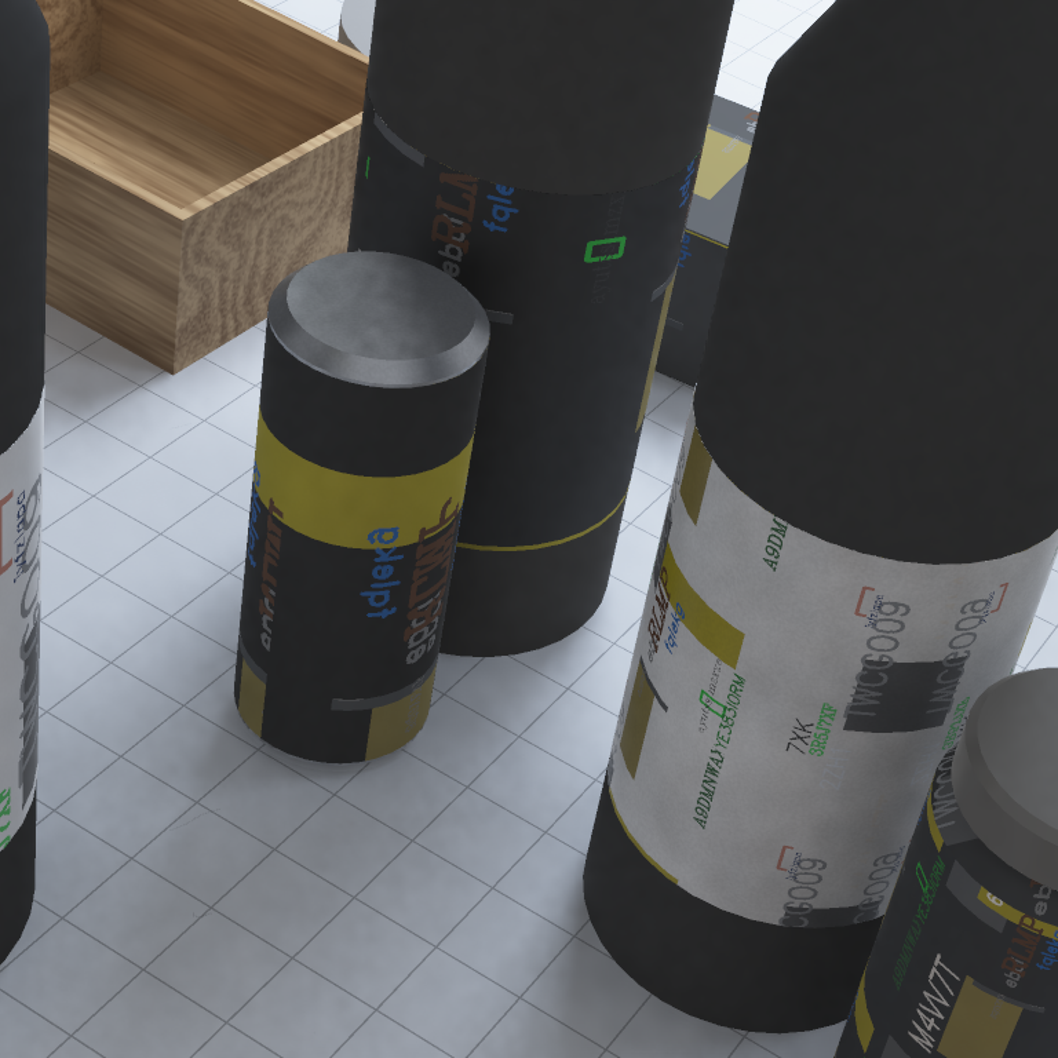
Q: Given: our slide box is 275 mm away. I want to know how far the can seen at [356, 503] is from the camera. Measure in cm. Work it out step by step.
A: True span ≈ 5.1 cm
Endpoints: (252, 492), (457, 525)
Apparent span = √((457 - 252)² + (525 - 492)²) = 208 px
Focal length ≈ 2360 px
Distance = focal length · true span / apparent span = 2360 · 5.1 / 208 = 57.9 cm
